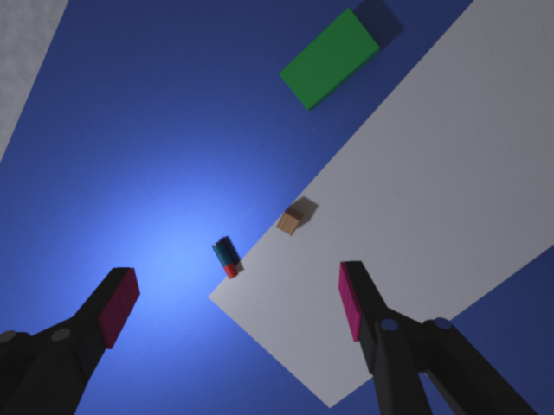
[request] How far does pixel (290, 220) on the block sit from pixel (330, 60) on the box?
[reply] Roughly 0.175 m.
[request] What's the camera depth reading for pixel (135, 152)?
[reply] Roughly 0.456 m.
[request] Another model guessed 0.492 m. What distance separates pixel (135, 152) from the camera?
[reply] Roughly 0.456 m.
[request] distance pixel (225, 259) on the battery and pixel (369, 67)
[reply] Roughly 0.284 m.
